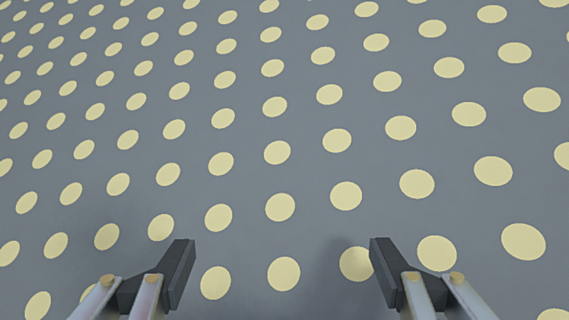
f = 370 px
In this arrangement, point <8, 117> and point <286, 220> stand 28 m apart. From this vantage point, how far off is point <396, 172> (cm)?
about 19.5 centimeters
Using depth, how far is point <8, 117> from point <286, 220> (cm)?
About 27.6 centimeters, going by the photo. Is 28 m a typo?
